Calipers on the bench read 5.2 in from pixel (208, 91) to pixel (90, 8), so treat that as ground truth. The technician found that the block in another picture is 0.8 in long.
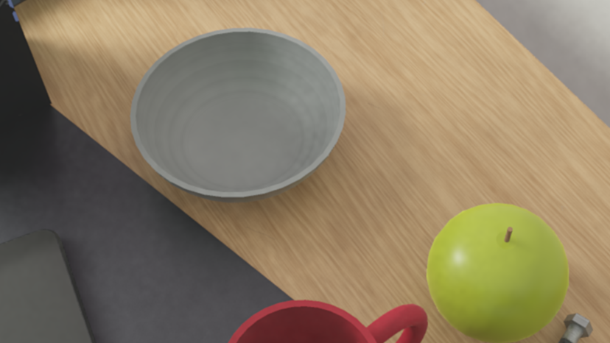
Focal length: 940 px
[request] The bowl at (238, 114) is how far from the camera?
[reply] 25.2 in
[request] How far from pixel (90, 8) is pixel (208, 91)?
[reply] 5.2 in
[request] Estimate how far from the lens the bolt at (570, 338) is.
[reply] 21 in
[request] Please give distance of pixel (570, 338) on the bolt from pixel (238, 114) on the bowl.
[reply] 10.3 in
